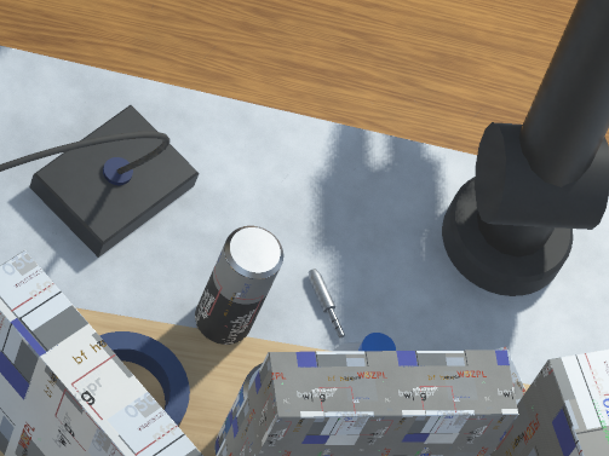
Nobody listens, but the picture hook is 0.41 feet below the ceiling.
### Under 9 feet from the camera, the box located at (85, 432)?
yes

